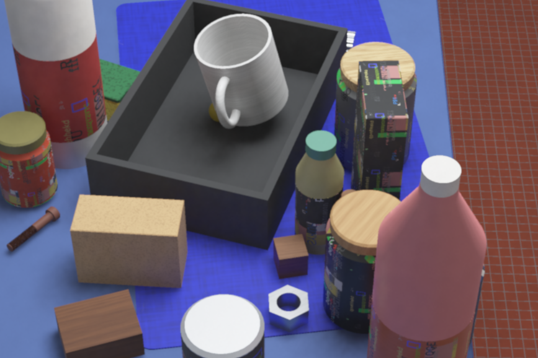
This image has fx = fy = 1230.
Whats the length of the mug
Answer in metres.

0.13m

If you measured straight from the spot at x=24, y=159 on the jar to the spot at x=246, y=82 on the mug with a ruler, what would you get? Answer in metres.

0.25m

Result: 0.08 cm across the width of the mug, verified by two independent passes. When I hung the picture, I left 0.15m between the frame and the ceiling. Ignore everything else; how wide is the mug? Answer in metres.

It looks closer to 0.08m, so I'd double-check that 0.08 cm.

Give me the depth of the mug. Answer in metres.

1.33m

